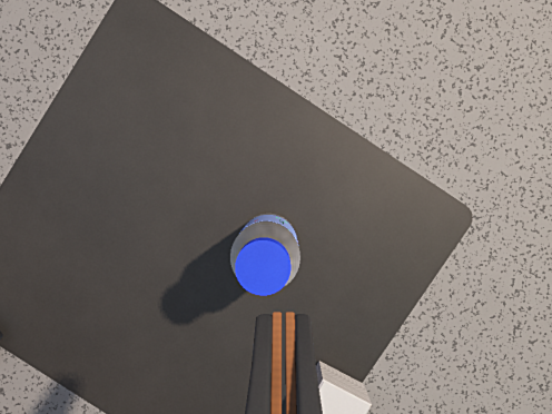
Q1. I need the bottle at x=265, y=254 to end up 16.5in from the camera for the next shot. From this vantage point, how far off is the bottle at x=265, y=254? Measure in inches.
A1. 10.9

